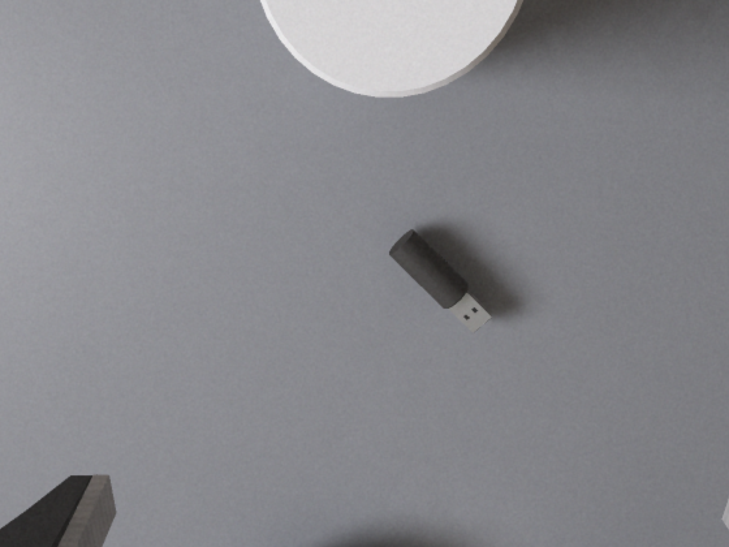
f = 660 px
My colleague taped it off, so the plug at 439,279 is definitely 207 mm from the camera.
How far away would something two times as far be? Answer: That would be 414 mm.
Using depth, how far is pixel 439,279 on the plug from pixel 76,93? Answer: I get 130 mm.
